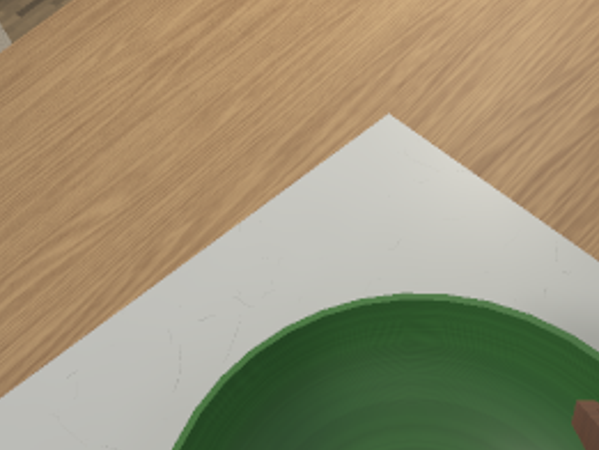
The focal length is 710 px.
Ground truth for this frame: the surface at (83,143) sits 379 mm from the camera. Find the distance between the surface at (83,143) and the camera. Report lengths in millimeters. The camera is 379 mm from the surface at (83,143).
